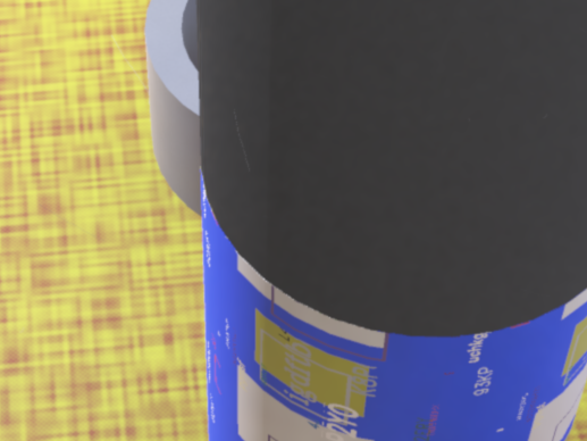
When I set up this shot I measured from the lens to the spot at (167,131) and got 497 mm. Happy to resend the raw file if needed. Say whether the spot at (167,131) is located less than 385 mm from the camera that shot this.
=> No.
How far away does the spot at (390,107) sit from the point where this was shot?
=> Depth: 251 mm.
